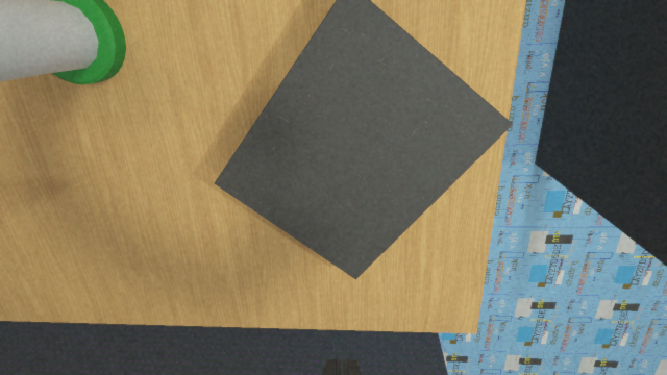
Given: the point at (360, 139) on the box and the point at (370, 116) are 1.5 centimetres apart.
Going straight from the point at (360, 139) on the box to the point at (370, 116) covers 1.5 centimetres.
